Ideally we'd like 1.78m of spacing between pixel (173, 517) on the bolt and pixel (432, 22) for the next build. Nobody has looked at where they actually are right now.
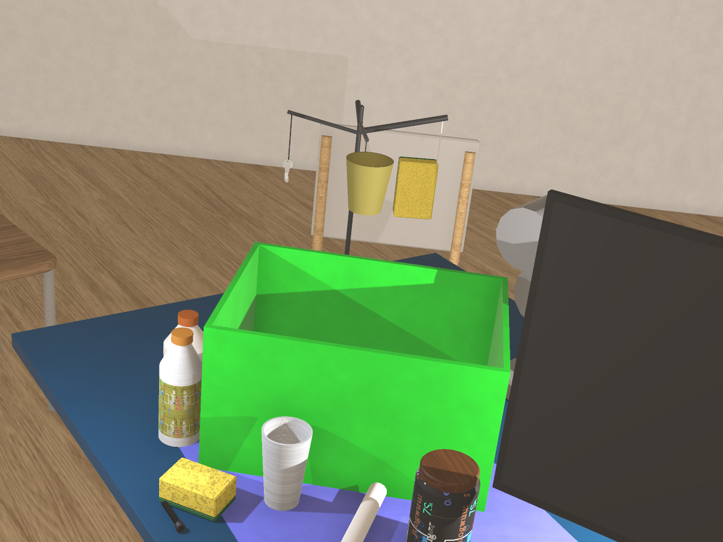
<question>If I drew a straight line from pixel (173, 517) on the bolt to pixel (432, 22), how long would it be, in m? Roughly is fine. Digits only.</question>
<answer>3.64</answer>
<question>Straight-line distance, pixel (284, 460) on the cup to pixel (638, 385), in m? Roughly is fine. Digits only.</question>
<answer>0.47</answer>
